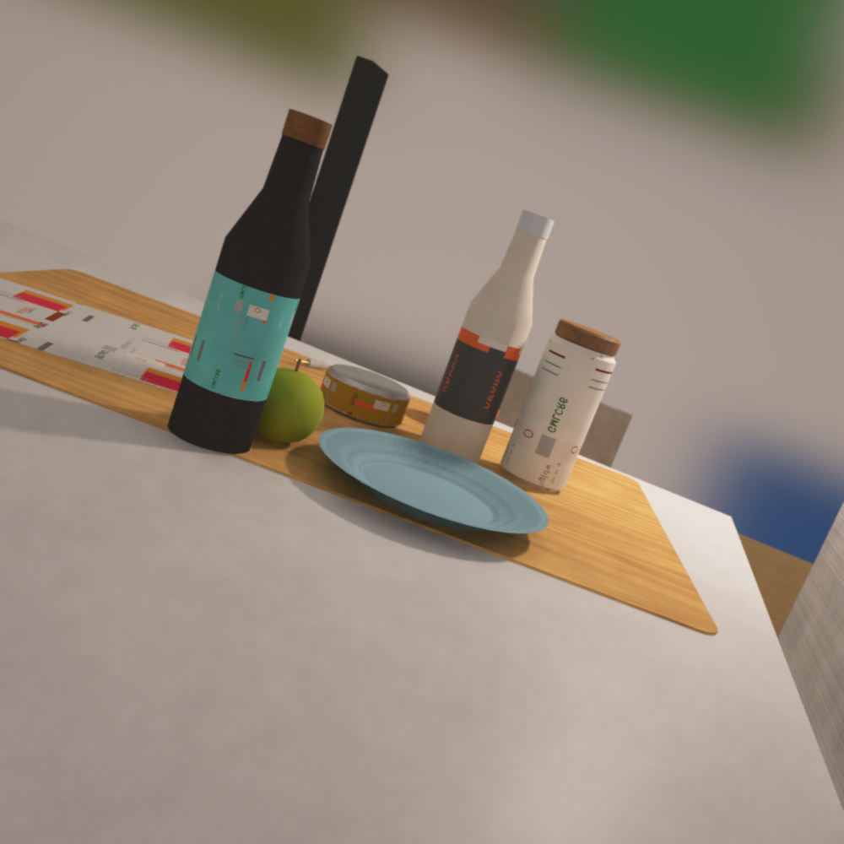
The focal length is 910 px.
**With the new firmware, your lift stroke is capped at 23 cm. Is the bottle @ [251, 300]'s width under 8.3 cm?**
Yes

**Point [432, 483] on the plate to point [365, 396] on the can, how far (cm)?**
14.6 cm

